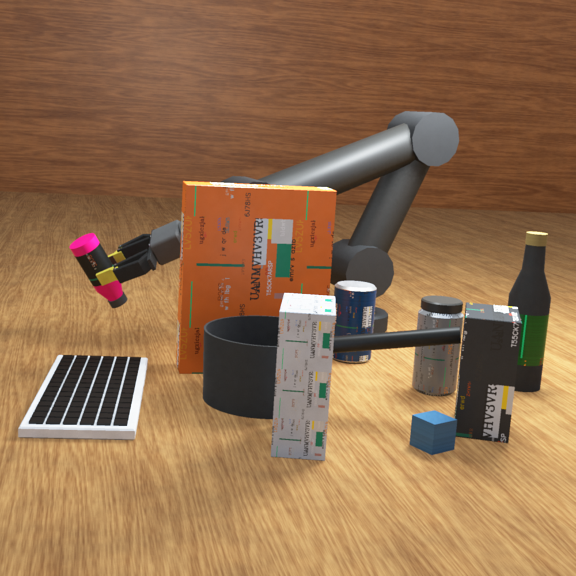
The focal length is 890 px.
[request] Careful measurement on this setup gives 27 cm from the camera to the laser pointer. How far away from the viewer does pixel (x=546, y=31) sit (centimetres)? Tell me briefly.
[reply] 399.7 cm or so.
